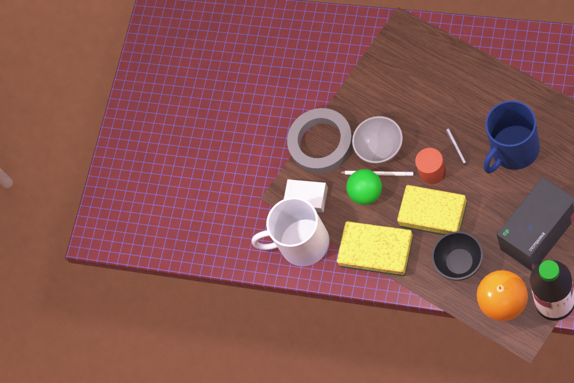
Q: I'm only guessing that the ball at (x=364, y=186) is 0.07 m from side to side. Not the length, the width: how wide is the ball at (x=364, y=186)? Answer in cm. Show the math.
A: Distance from the camera ≈ 250.0 cm
Edge pixels: (346, 187), (381, 187)
Size in the image = 381 - 346 = 35 px
Focal length ≈ 1490 px
Physical size = distance from the camera * size in the image / focal length = 250.0 * 35 / 1490 = 5.9 cm
